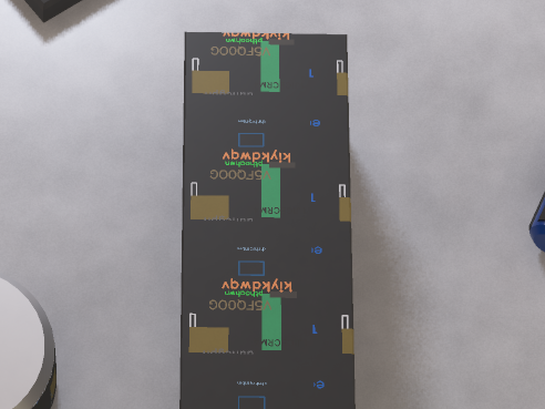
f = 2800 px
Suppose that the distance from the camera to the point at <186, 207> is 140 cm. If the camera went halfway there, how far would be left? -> 70 cm
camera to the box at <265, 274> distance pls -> 138.2 cm
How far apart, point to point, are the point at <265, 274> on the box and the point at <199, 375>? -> 6.4 cm
